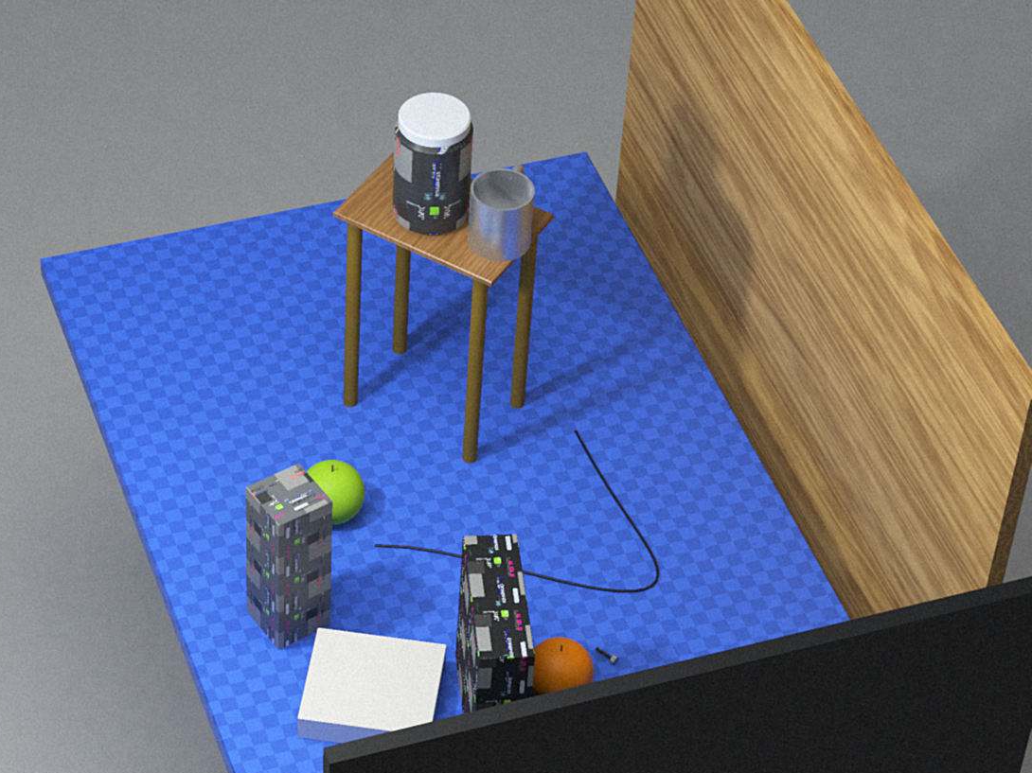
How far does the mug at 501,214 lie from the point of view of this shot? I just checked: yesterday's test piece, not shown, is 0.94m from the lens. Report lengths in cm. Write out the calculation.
True size ≈ 7.1 cm
Edge pixels: (470, 210), (532, 214)
Size in the image = √((532 - 470)² + (214 - 210)²) = 62 px
Focal length ≈ 3240 px
Depth = focal length · true size / size in the image = 3240 · 7.1 / 62 = 371.0 cm
